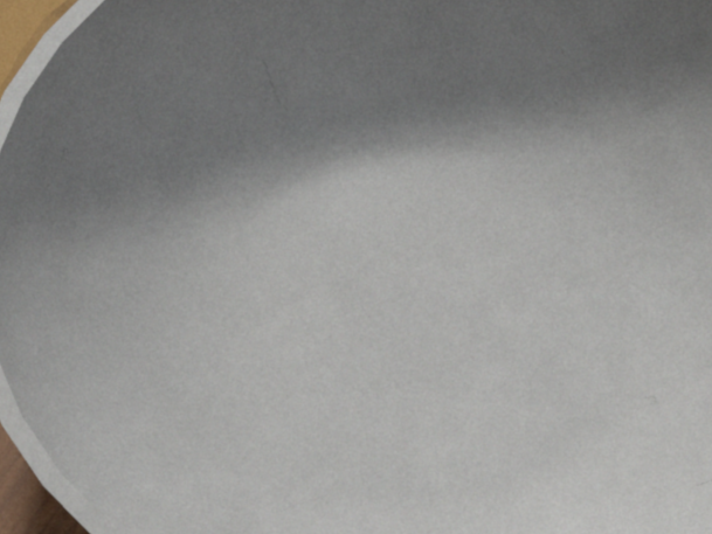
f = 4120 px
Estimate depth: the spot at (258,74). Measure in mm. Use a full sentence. Seen from the camera, the spot at (258,74) lies at a depth of 620 mm.
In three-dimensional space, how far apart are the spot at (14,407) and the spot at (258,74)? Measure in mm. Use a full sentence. Measured point to point, the spot at (14,407) and the spot at (258,74) are 79 mm apart.
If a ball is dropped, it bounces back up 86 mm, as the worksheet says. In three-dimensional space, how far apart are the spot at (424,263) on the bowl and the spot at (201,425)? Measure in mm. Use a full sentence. The Euclidean distance from the spot at (424,263) on the bowl to the spot at (201,425) measures 43 mm.
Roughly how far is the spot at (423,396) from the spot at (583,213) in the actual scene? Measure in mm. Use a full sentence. The vector from the spot at (423,396) to the spot at (583,213) has a length of 40 mm.
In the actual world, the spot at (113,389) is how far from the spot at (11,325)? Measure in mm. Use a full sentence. In the real scene, the spot at (113,389) and the spot at (11,325) are separated by 20 mm, point to point.
